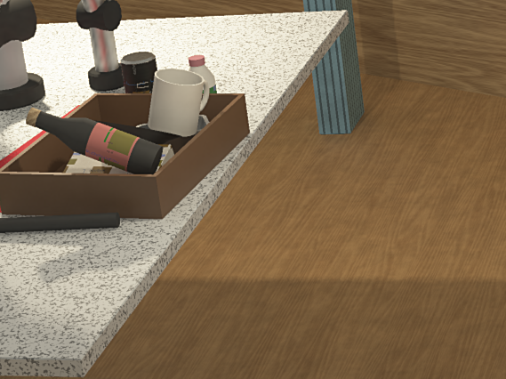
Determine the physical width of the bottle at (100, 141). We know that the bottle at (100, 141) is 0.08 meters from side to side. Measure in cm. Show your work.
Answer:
Physical size = 8.0 cm, as given
No estimate is needed, so the answer is 8.0 cm.
